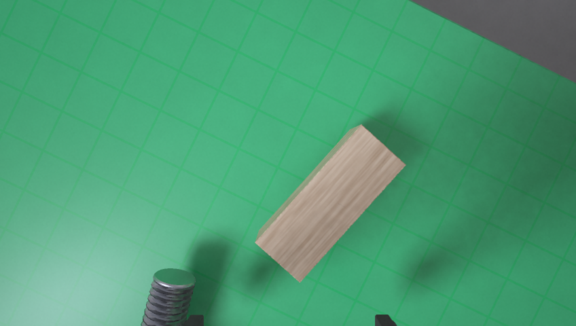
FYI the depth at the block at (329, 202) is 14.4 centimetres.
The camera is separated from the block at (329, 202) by 14.4 centimetres.
